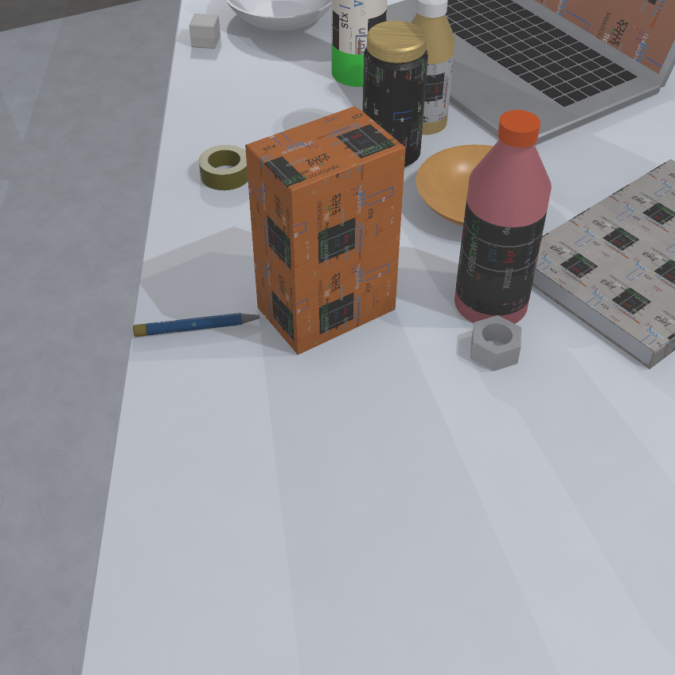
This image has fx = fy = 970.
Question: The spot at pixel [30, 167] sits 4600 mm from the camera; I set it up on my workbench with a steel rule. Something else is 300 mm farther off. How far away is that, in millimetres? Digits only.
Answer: 4900

